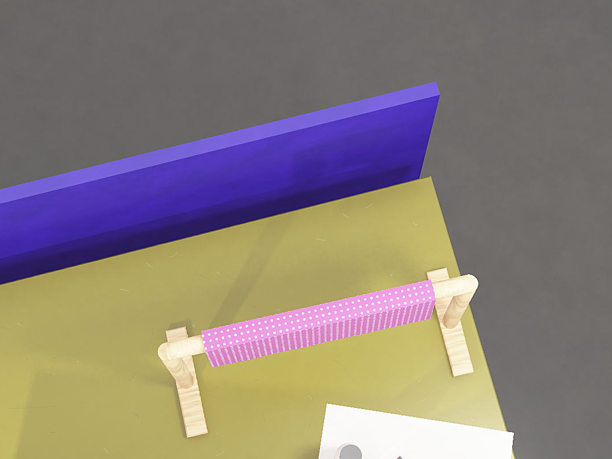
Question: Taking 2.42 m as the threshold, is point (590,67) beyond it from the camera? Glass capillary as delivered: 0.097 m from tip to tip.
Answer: yep

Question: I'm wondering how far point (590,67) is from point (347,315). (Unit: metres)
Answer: roughly 1.46 m

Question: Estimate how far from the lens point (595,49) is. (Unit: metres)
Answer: roughly 2.91 m

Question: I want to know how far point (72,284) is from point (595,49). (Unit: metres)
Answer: roughly 1.48 m

